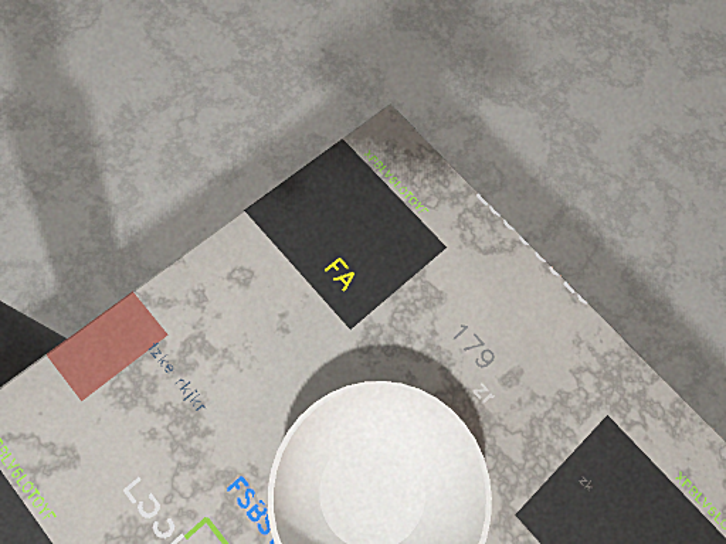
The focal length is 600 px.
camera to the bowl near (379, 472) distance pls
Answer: I'd estimate 35.8 centimeters.
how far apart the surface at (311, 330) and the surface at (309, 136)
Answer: I'd say 99.4 centimeters.
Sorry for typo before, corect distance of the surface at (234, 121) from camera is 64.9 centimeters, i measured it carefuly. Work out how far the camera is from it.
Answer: The depth is 64.9 centimeters.
